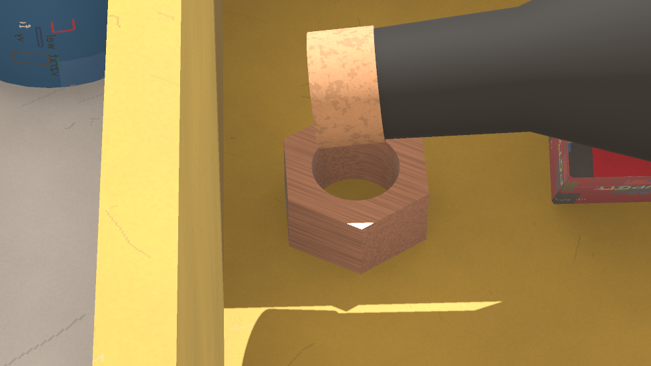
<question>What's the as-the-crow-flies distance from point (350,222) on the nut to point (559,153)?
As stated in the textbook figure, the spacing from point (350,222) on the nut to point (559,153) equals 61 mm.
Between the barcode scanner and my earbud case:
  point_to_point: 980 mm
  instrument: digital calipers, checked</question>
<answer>It comes to 61 mm.</answer>
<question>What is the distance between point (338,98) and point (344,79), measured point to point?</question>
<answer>It comes to 5 mm.</answer>
